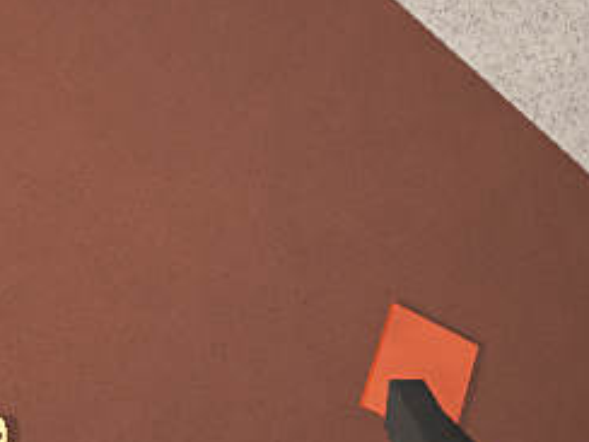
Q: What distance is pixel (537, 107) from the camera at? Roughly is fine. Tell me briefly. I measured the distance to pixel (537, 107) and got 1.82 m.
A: 1.82 m.
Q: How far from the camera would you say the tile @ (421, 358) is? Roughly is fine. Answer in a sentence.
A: The camera is 0.45 m from the tile @ (421, 358).
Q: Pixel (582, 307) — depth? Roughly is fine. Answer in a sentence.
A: The depth is 0.51 m.
